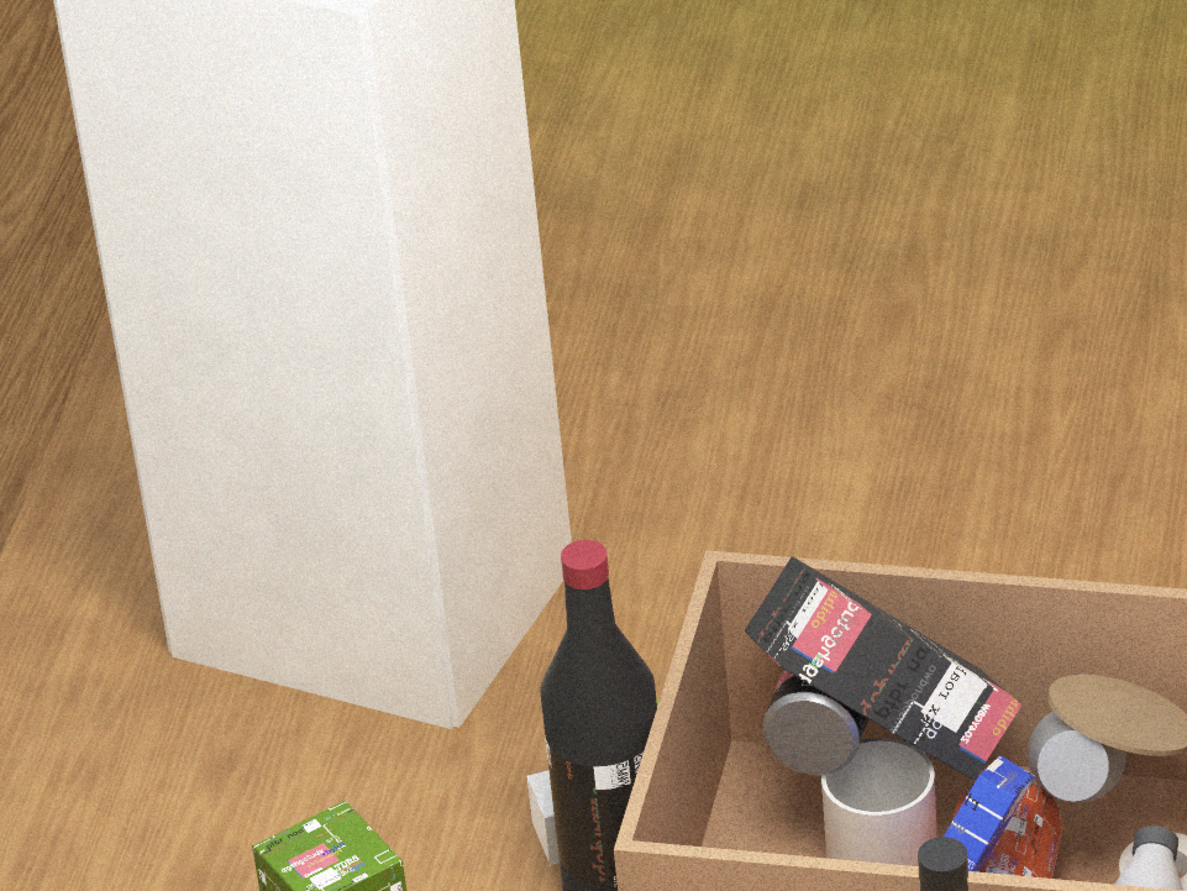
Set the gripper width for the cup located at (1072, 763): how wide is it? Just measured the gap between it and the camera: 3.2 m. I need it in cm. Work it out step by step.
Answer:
Distance from the camera = 320.0 cm, as given
Edge pixels: (1030, 741), (1112, 787)
Size in pixels = √((1112 − 1030)² + (787 − 741)²) = 94 px
Focal length ≈ 4860 px
Physical size = distance from the camera × size in pixels ÷ focal length = 320.0 × 94 ÷ 4860 = 6.2 cm
